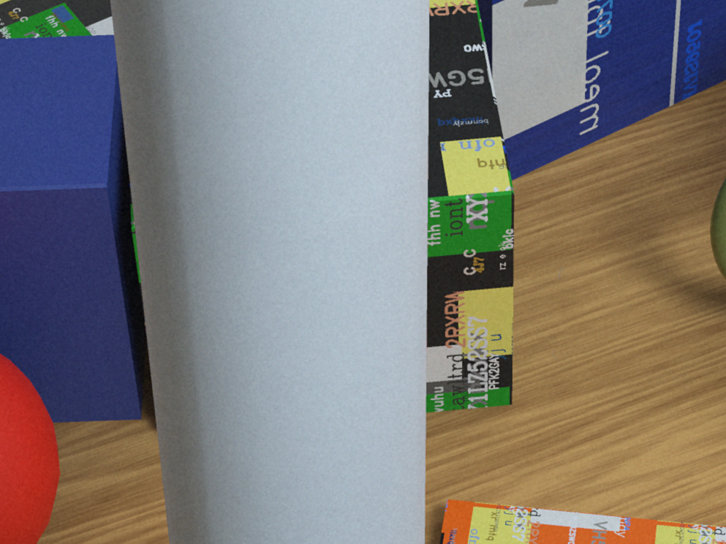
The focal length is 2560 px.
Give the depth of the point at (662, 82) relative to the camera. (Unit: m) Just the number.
0.829
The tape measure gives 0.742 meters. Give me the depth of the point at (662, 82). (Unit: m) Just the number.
0.742
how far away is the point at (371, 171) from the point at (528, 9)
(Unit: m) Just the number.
0.384
